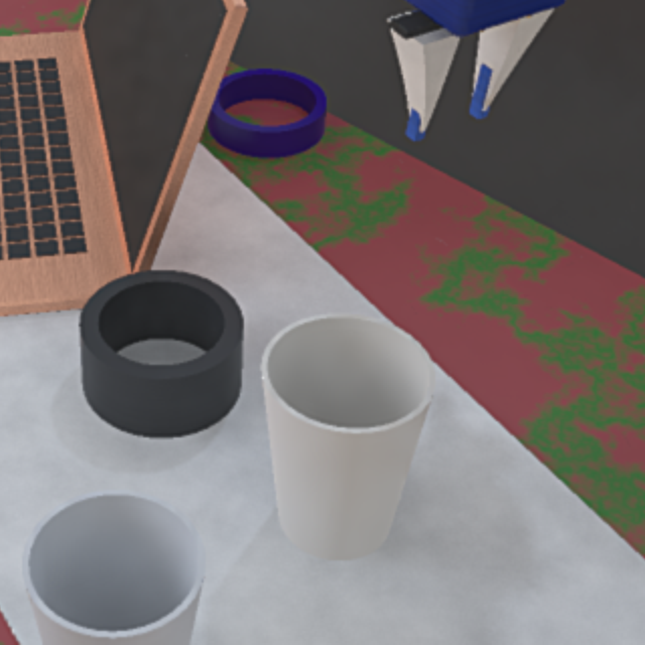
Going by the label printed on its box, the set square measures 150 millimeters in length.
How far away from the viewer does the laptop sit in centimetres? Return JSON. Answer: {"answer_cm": 107.7}
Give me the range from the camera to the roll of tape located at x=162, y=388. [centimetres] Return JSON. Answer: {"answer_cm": 80.7}
